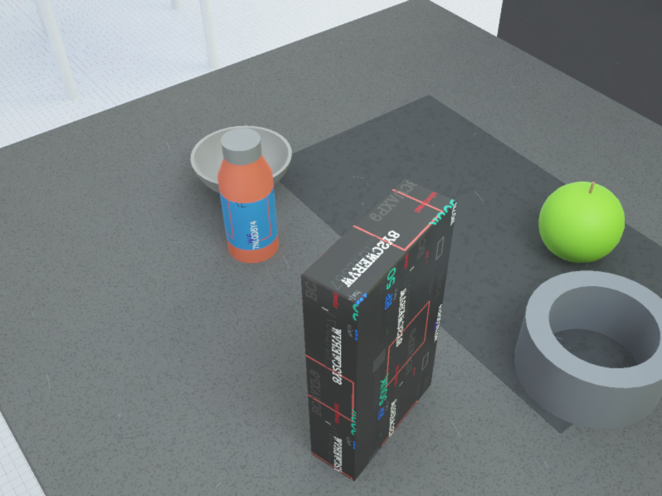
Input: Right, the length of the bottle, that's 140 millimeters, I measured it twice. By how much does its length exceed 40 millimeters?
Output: That comes to 100 millimeters.
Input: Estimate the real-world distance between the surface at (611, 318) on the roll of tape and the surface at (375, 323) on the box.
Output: It comes to 305 millimeters.
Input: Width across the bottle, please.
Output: 51 millimeters
